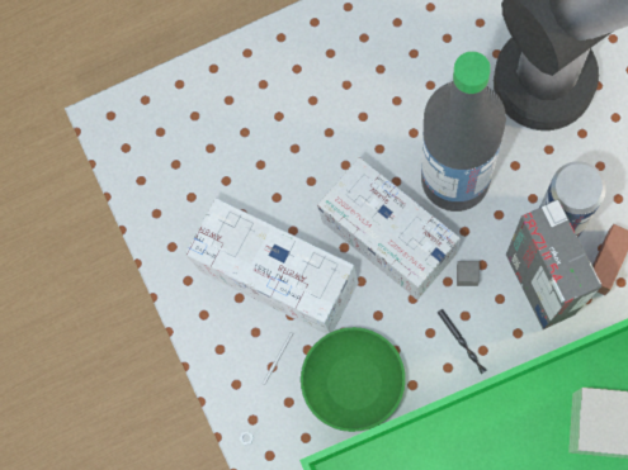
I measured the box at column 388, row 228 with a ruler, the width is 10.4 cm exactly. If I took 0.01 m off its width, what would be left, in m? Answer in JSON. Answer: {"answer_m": 0.094}
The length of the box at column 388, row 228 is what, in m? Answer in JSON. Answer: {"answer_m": 0.178}
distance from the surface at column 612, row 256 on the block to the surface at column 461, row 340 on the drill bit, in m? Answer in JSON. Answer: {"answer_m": 0.232}
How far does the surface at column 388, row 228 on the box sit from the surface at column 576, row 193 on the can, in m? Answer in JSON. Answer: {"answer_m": 0.246}
